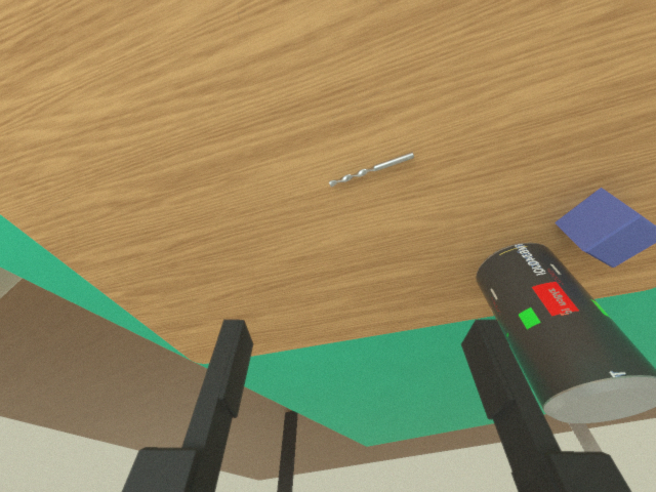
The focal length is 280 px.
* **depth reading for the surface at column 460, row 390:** 45 cm
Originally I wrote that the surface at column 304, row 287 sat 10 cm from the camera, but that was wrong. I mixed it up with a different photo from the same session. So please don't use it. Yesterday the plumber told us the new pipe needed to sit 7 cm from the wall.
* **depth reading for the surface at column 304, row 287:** 29 cm
